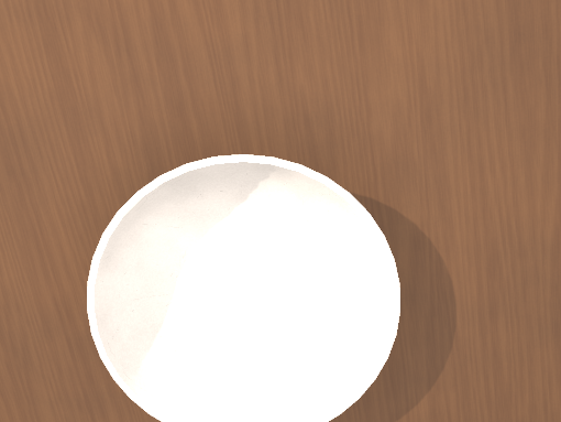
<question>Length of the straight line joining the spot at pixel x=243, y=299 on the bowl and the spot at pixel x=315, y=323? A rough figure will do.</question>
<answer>About 4 cm apart.</answer>
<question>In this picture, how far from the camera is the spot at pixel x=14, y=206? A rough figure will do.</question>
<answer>Estimated at 24 cm.</answer>
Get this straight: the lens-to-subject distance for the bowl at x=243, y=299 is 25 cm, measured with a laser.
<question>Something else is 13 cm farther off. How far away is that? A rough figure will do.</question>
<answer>That comes to 38 cm.</answer>
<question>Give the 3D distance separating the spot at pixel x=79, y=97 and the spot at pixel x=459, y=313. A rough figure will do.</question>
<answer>20 cm</answer>
